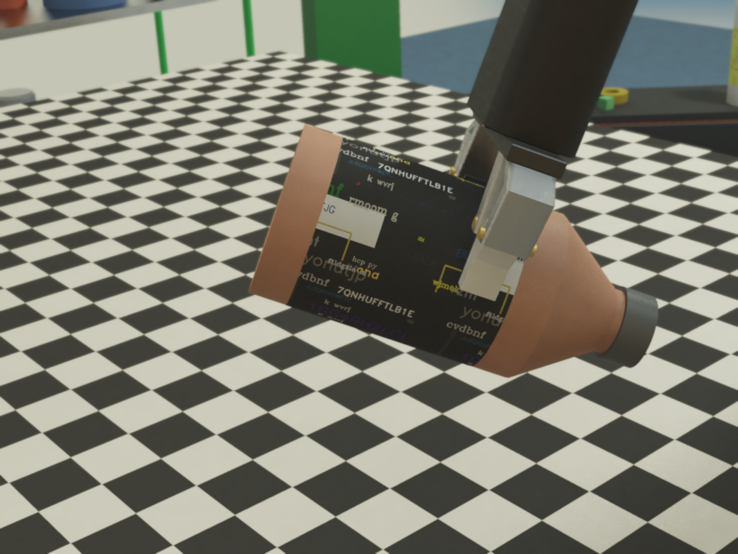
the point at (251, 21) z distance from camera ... 1538 mm
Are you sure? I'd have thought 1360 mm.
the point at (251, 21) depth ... 1538 mm
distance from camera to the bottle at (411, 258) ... 402 mm
